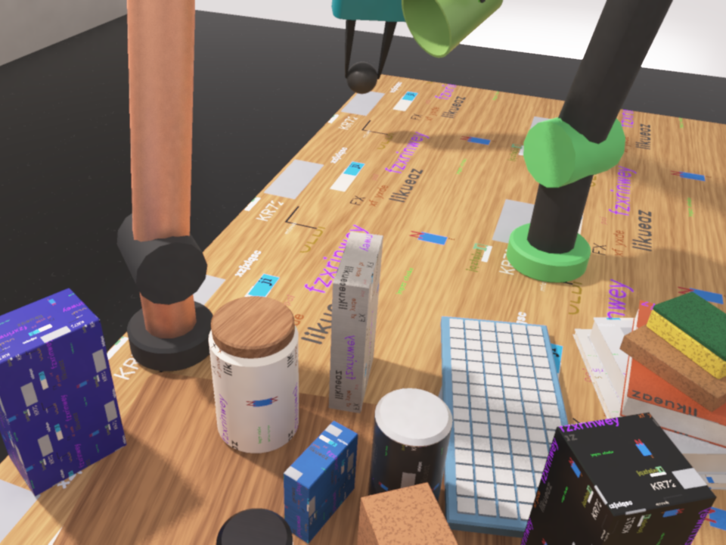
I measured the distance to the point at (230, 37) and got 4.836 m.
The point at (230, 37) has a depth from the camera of 4.836 m.
